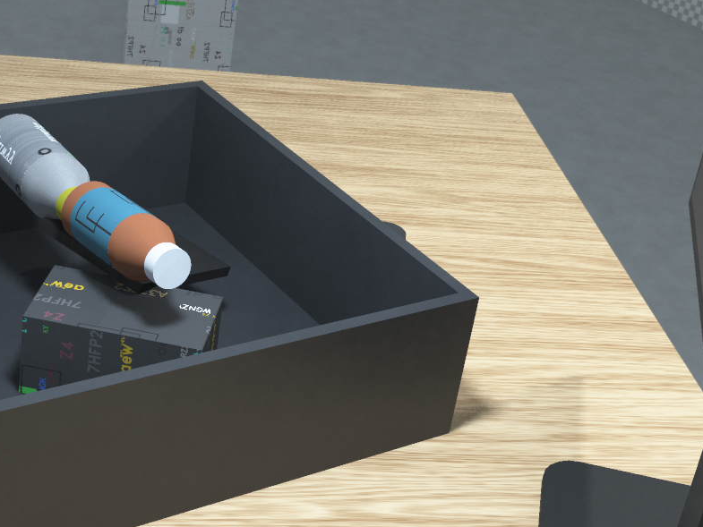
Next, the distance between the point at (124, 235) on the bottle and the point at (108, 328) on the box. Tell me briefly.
I get 6.7 centimetres.

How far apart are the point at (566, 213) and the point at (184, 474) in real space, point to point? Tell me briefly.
I'd say 63.4 centimetres.

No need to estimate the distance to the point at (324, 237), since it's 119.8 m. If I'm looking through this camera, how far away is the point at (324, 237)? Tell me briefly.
That 119.8 m doesn't fit this picture. I'd estimate 119.8 centimetres.

